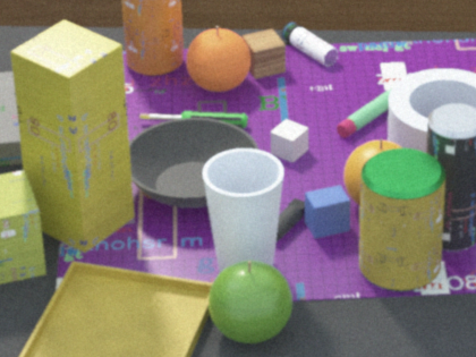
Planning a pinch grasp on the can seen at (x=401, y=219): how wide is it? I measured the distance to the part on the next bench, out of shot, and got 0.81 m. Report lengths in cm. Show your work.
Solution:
Distance from the camera ≈ 157.5 cm
Opposite edges: (361, 218), (442, 220)
Size in the image = √((442 − 361)² + (220 − 218)²) = 81 px
Focal length ≈ 1800 px
Real size = distance from the camera × size in the image ÷ focal length = 157.5 × 81 ÷ 1800 = 7.1 cm
